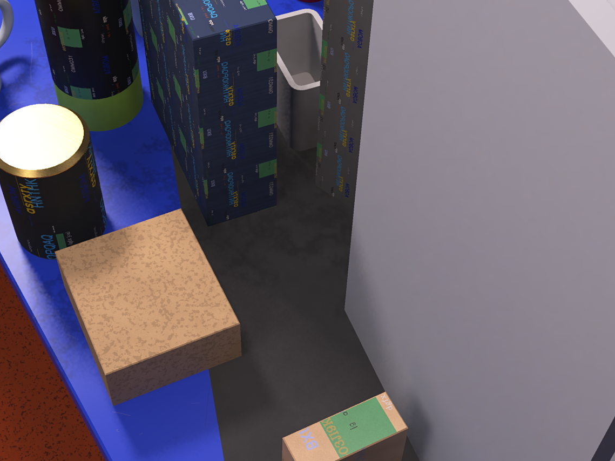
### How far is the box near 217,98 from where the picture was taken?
around 770mm

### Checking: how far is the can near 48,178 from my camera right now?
around 777mm

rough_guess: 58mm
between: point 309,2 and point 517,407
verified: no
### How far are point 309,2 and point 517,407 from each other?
around 598mm

